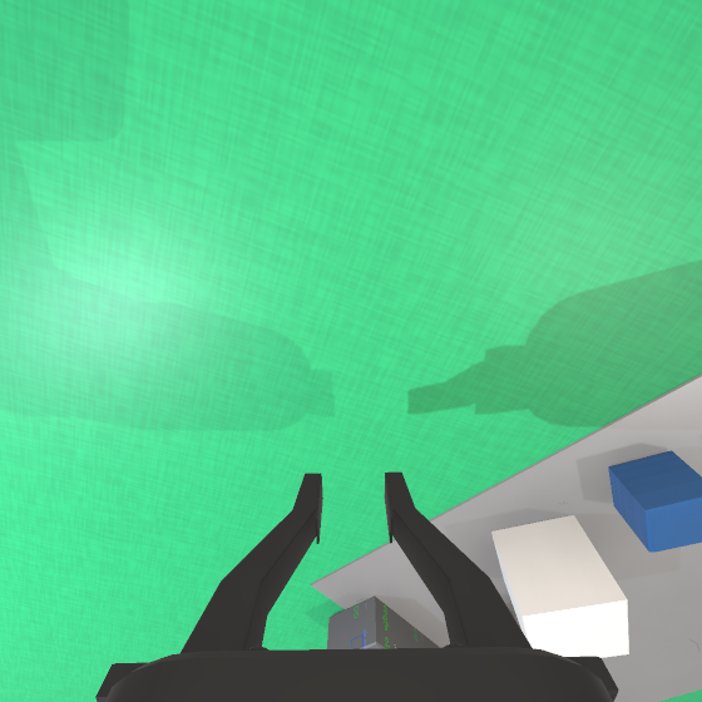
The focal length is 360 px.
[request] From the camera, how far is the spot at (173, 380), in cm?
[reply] 15.5 cm.
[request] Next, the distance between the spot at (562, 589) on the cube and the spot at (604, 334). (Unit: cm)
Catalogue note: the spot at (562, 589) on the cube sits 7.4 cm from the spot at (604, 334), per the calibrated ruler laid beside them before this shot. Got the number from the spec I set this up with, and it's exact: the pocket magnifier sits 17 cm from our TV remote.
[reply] I get 7.4 cm.
